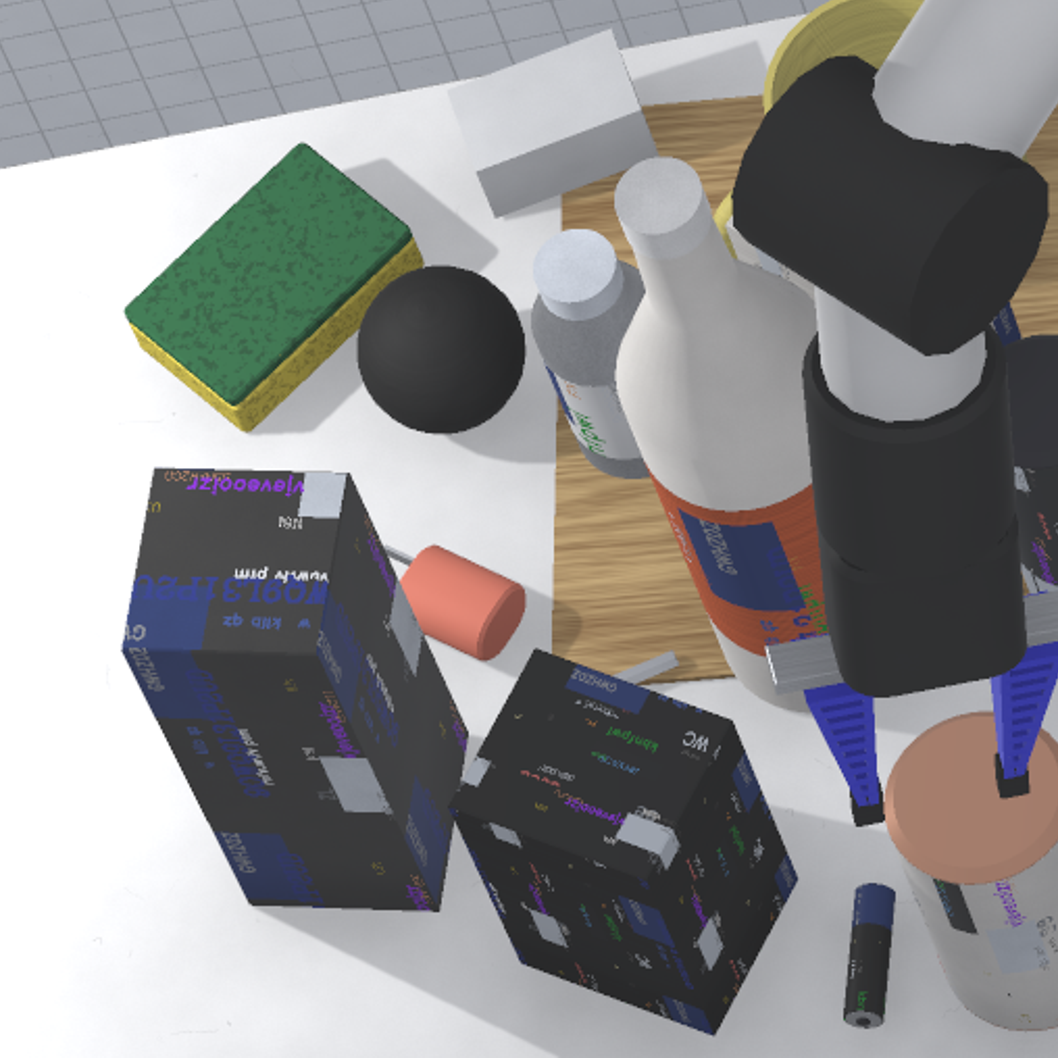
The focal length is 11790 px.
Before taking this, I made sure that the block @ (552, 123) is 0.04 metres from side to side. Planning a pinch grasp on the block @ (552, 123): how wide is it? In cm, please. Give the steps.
Real size: about 4.0 cm (as stated)
So the width is 4.0 cm.
